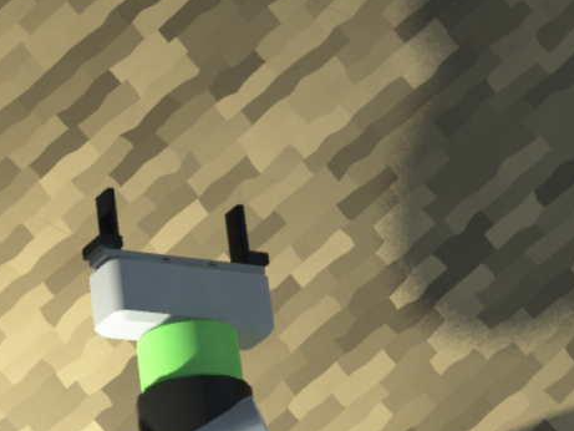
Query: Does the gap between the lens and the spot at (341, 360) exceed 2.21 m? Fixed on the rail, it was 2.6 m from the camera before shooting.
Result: Yes
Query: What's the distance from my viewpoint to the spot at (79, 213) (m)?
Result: The camera is 2.61 m from the spot at (79, 213).
